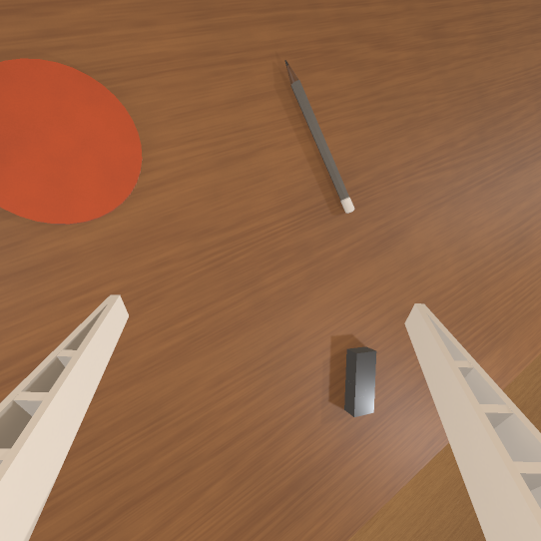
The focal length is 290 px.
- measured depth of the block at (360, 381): 27.8 centimetres
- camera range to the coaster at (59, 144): 18.3 centimetres
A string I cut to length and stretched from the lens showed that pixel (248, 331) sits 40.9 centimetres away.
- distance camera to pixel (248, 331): 40.9 centimetres
